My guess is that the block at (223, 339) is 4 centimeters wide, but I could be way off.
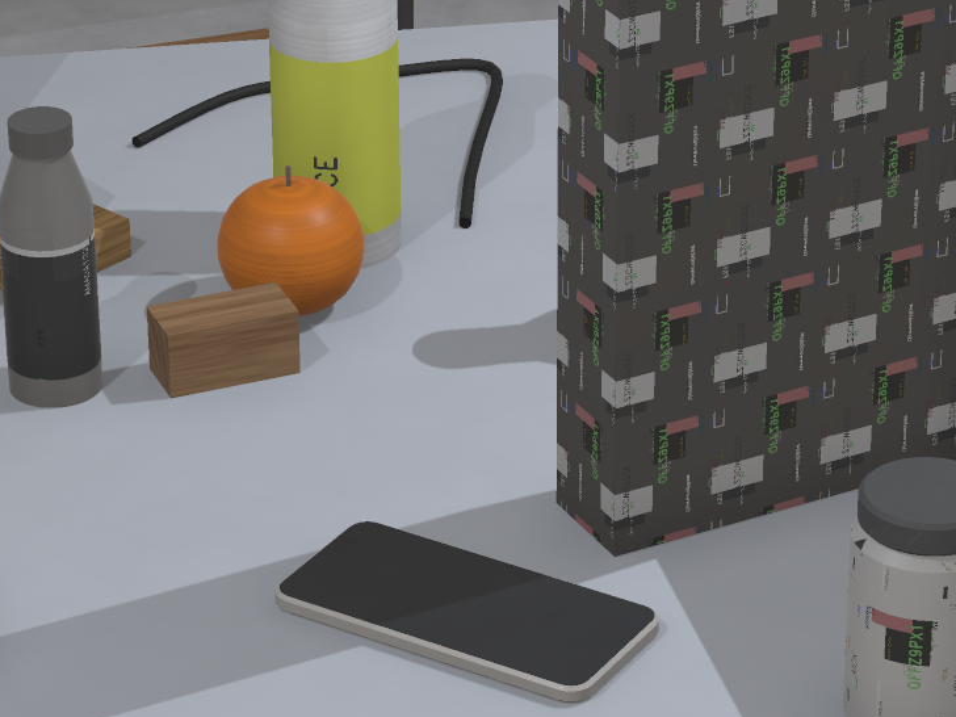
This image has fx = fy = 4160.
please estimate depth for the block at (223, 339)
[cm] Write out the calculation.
True size ≈ 4.4 cm
Edge pixels: (215, 294), (232, 385)
Apparent size = √((232 − 215)² + (385 − 294)²) = 93 px
Distance from the camera = focal length × true size / apparent size = 4160 × 4.4 / 93 = 196.8 cm
